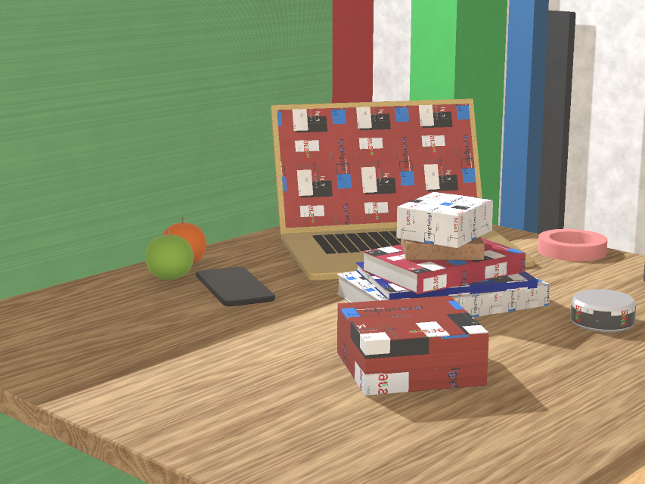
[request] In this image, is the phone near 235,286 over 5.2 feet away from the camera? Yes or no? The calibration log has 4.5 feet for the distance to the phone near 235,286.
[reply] no
